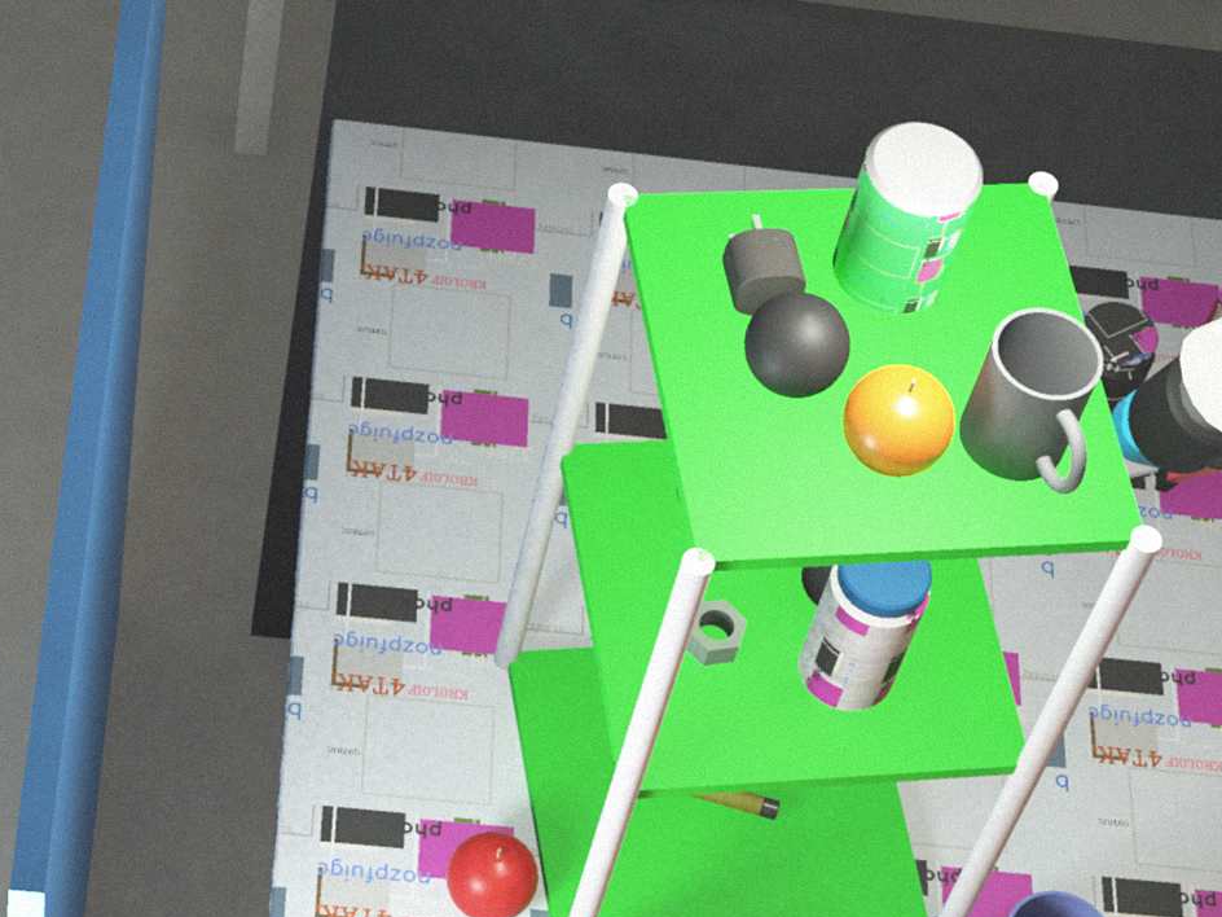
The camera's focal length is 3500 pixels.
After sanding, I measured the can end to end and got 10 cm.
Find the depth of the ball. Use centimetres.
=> 170
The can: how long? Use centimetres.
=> 10
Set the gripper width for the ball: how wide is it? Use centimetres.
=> 5
